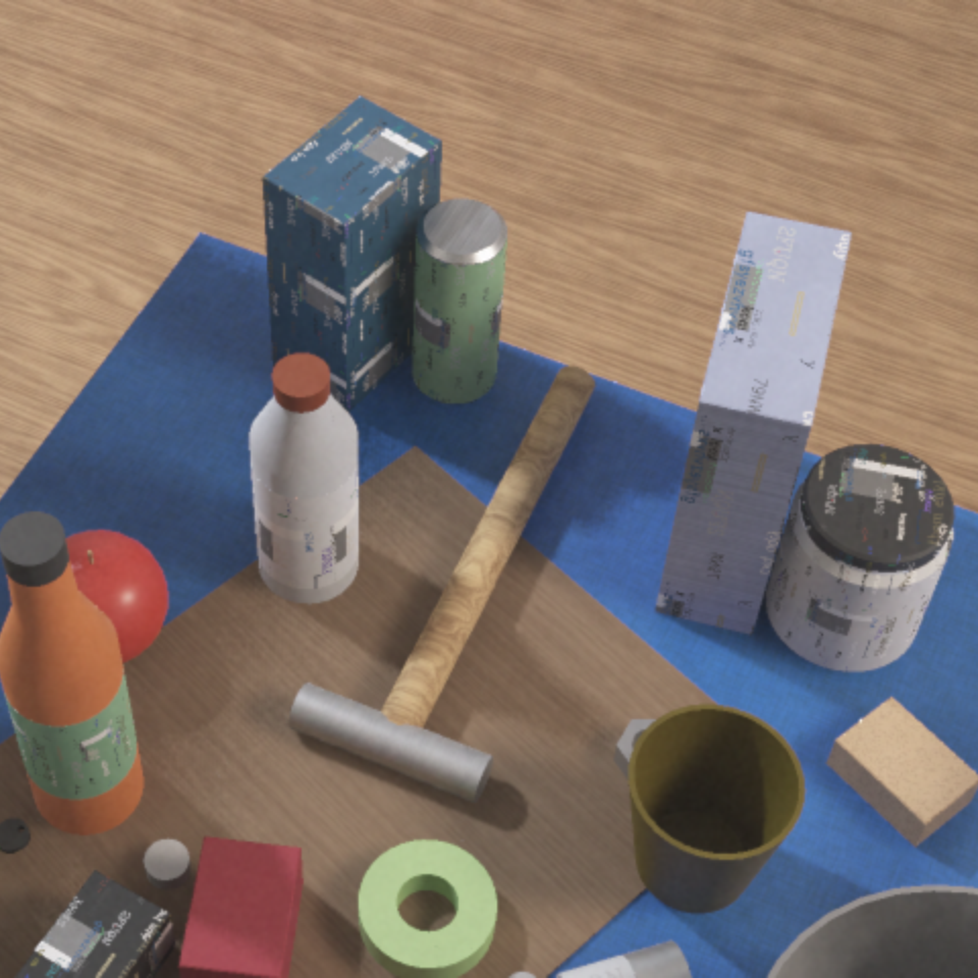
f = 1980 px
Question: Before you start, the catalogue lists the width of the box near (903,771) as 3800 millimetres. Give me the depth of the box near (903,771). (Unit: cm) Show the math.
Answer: 3800 millimetres can't be right, so I'll go by the picture.
True span ≈ 6.7 cm
Opposite edges: (856, 725), (952, 816)
Span in the image = √((952 − 856)² + (816 − 725)²) = 132 px
Distance from the camera = focal length × true span / span in the image = 1980 × 6.7 / 132 = 100.5 cm
